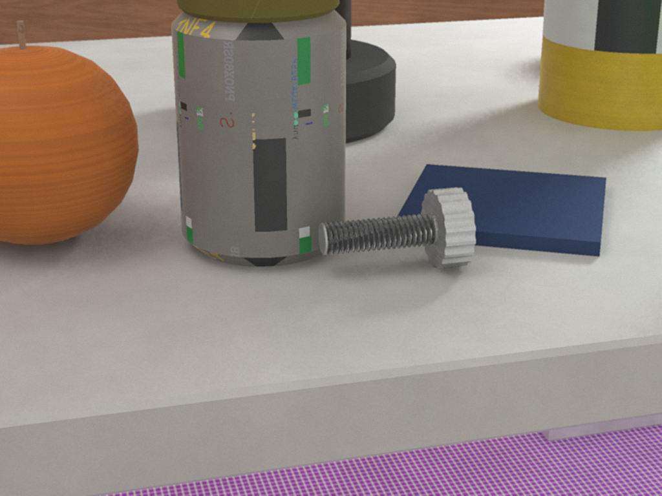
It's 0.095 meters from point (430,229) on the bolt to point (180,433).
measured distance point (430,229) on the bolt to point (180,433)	0.095 meters
